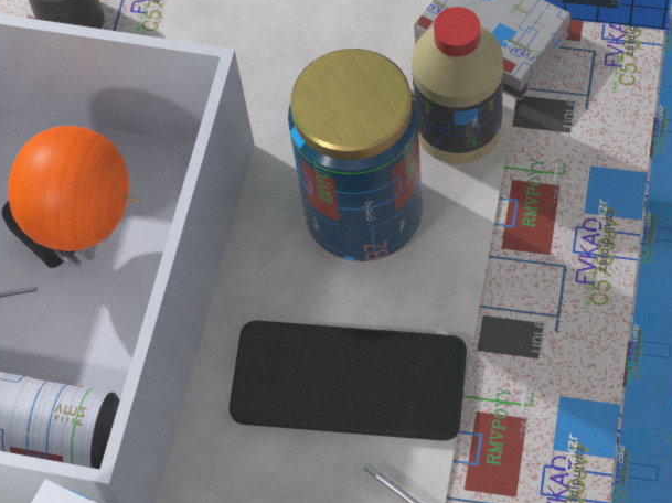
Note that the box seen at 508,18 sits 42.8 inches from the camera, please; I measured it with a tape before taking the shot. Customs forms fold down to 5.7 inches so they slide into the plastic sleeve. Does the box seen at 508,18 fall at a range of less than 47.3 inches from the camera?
yes
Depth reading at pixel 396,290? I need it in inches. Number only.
40.8
